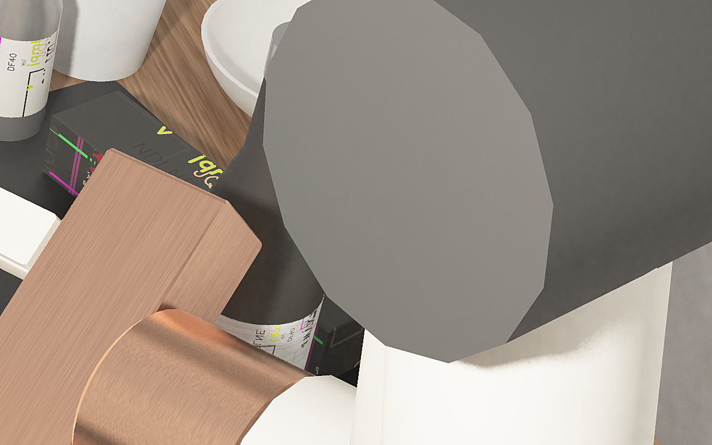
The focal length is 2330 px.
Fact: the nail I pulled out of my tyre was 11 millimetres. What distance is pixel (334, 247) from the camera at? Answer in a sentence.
Pixel (334, 247) has a depth from the camera of 611 millimetres.
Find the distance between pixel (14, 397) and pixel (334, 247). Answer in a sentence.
The 3D distance between pixel (14, 397) and pixel (334, 247) comes to 253 millimetres.
